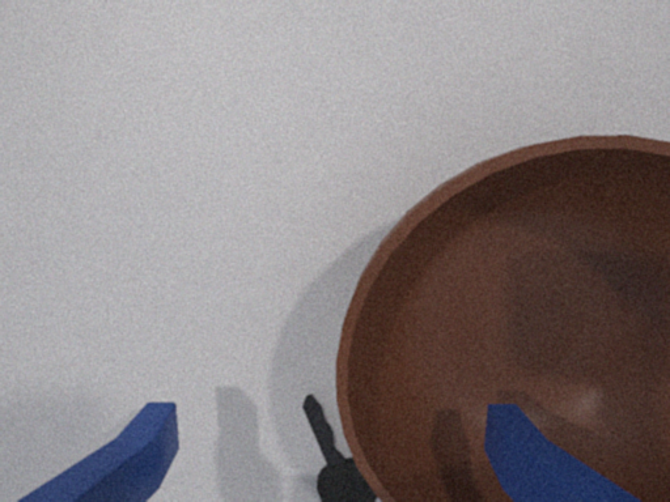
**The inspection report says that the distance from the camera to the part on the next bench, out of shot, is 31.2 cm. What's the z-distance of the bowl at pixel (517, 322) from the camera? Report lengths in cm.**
16.9

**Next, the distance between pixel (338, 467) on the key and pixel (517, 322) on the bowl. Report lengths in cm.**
8.5

